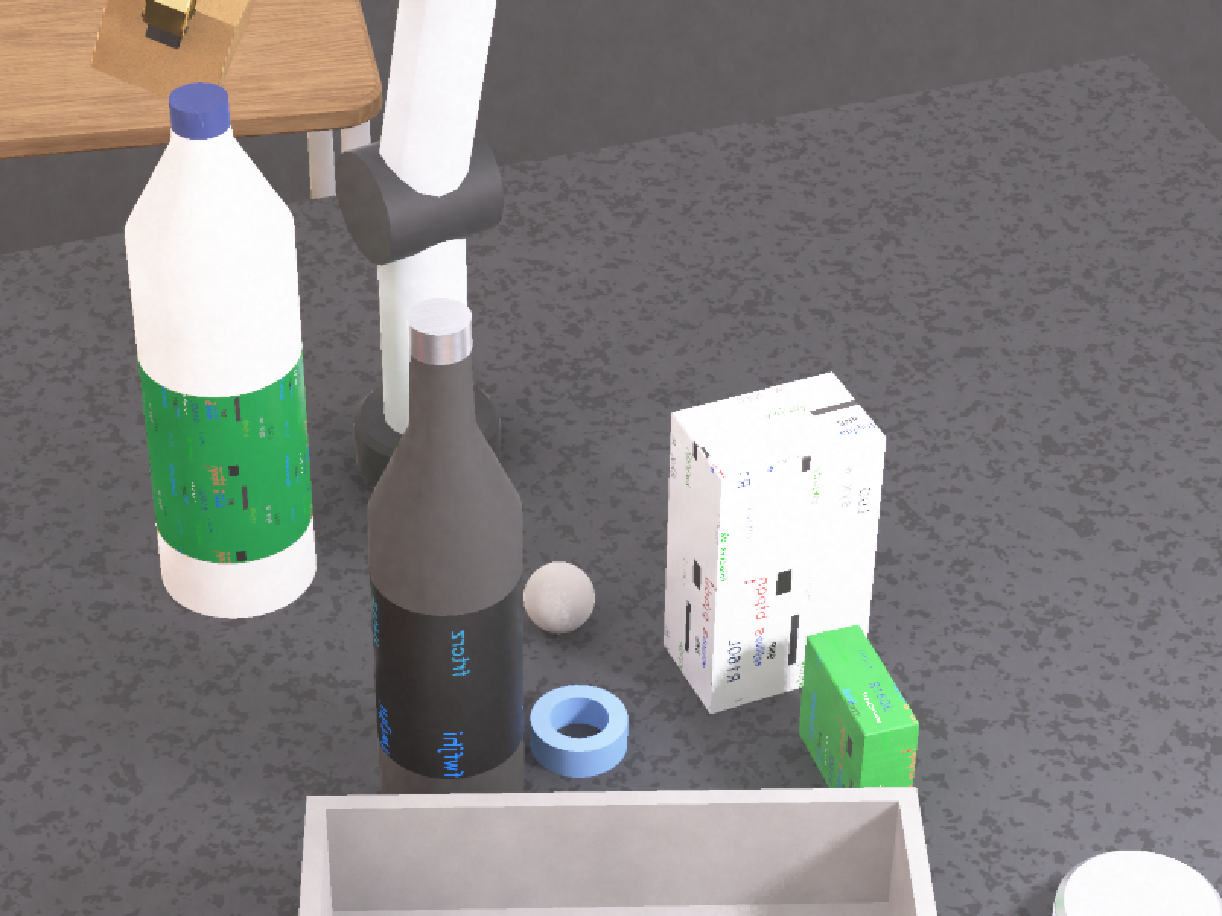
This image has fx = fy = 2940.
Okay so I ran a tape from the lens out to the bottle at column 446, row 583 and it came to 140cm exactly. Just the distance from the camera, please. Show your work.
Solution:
Depth ≈ 140.0 cm (given)
So the depth is 140.0 cm.
